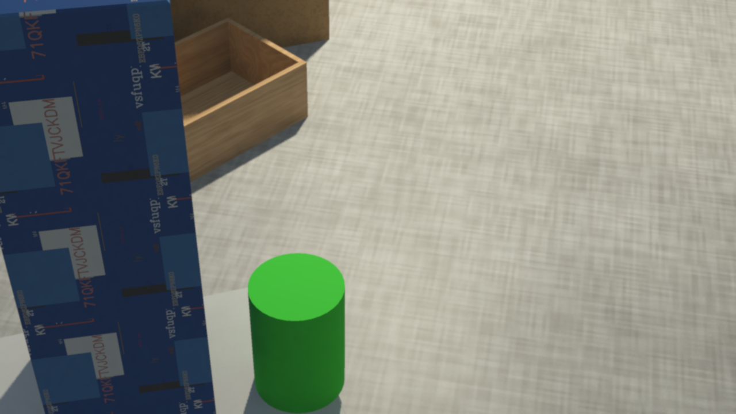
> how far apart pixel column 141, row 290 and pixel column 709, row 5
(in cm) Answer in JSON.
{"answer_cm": 65.5}
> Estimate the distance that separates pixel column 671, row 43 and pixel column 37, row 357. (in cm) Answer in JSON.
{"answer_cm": 60.6}
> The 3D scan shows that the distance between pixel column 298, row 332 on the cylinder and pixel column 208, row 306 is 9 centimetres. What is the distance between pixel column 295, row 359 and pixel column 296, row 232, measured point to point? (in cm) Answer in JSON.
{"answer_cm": 25.6}
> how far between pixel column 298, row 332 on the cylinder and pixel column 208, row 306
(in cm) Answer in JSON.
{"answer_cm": 9}
